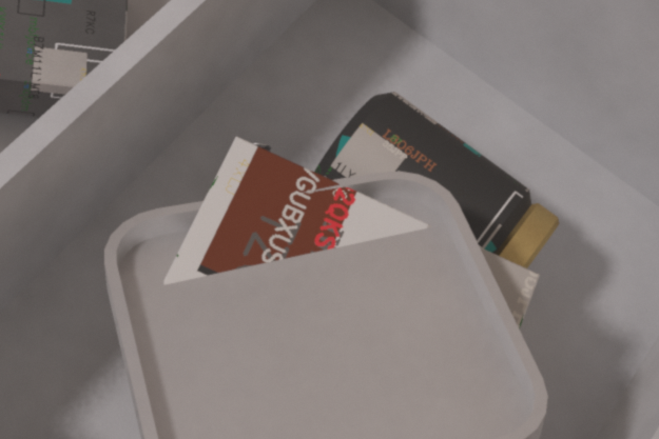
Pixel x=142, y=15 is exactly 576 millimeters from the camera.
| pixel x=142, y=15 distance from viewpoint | 576 millimeters |
